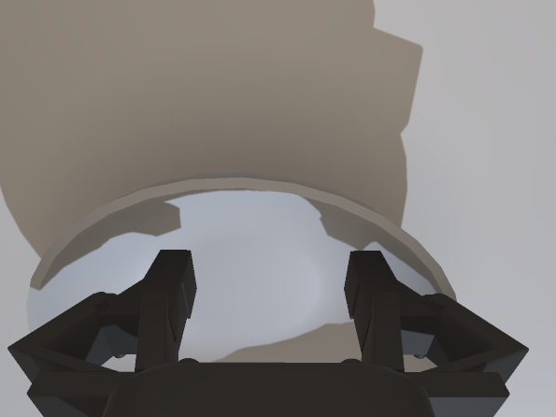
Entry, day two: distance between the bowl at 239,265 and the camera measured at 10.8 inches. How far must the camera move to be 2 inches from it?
8.8 inches.
